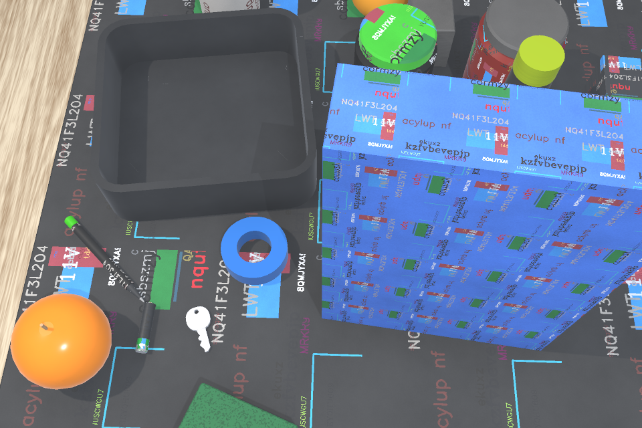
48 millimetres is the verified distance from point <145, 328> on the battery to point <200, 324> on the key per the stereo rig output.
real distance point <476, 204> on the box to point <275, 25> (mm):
405
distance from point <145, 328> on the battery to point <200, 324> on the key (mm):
48
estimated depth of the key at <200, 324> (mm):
596
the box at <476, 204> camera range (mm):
364
